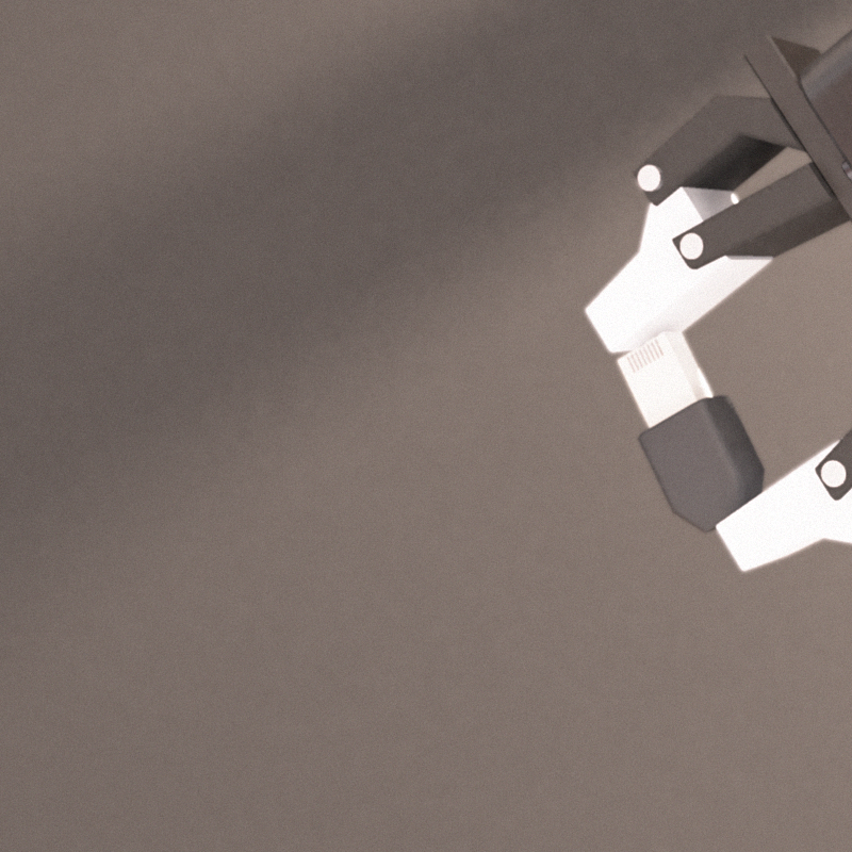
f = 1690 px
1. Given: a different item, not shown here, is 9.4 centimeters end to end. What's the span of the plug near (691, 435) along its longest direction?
The span of the plug near (691, 435) along its longest direction is 3.6 centimeters.
